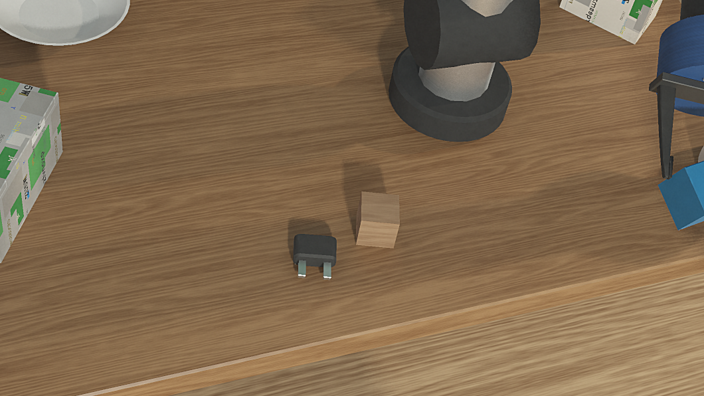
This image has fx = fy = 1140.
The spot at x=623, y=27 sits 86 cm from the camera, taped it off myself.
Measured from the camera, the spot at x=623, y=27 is 86 cm away.
